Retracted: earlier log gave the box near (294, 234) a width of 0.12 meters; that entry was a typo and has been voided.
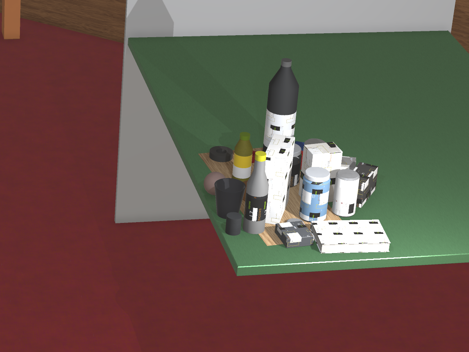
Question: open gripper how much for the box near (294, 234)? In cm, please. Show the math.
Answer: Distance from the camera ≈ 458.4 cm
Endpoints: (278, 236), (310, 232)
Apparent span = sqrt((310 - 278)^2 + (236 - 232)^2) = 32 px
Focal length ≈ 1690 px
Physical span = distance from the camera * apparent span / focal length = 458.4 * 32 / 1690 = 8.7 cm
